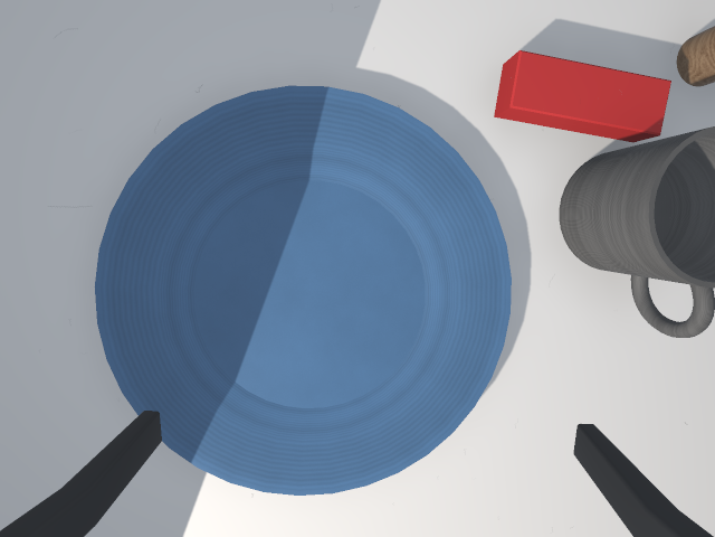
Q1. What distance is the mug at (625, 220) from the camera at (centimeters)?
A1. Around 24.5 centimetres.

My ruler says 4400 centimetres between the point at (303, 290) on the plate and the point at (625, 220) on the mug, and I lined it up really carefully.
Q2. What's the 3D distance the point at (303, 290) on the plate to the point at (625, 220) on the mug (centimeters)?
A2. That 4400 centimetres doesn't fit this picture. I'd estimate 19.6 centimetres.

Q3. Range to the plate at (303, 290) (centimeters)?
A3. Around 29.5 centimetres.

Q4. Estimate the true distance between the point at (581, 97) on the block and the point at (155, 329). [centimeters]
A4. Around 30.6 centimetres.

